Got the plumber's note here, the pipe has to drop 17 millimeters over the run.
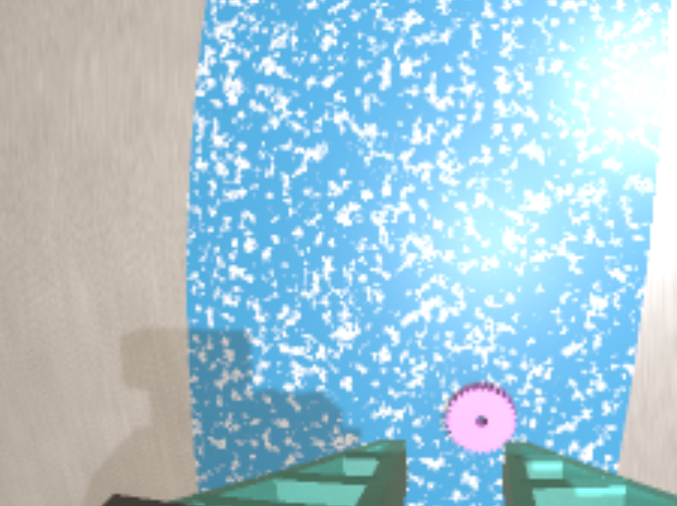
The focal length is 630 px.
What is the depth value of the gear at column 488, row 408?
Around 343 millimeters.
